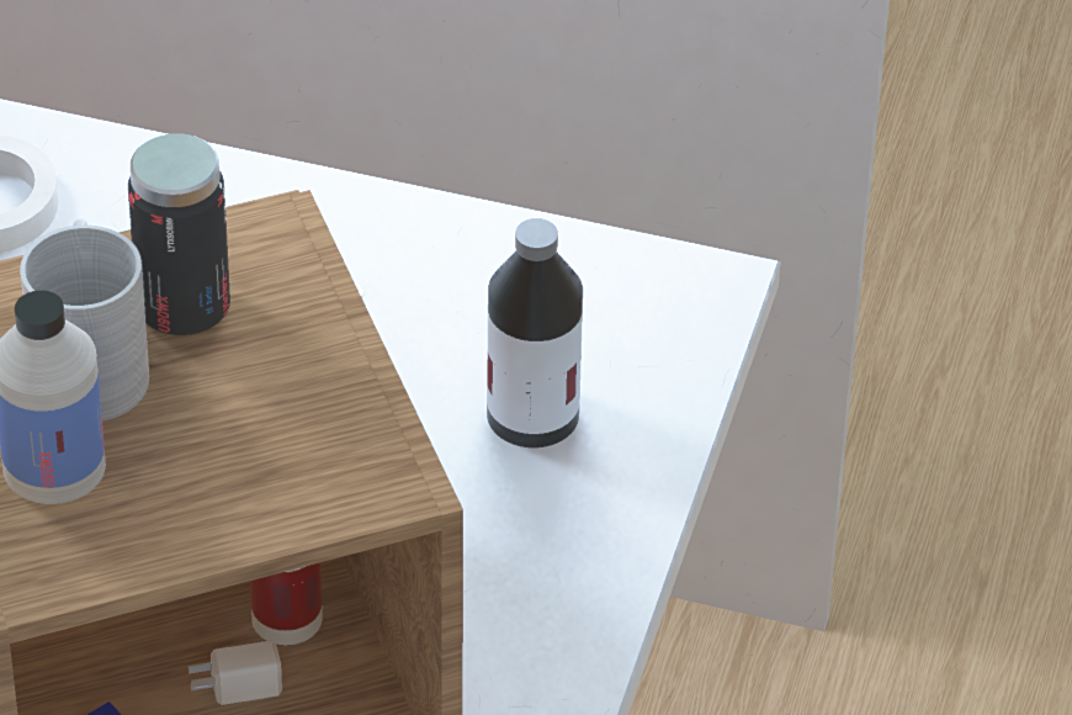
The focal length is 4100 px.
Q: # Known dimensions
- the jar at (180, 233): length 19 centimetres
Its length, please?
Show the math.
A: True span ≈ 19.0 cm (your figure)
Answer: 19.0 cm
